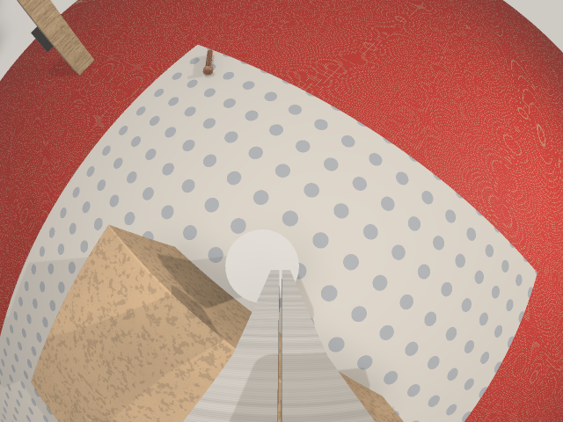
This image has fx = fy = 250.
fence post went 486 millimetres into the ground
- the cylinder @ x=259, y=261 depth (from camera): 121 millimetres.
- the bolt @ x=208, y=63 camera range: 262 millimetres.
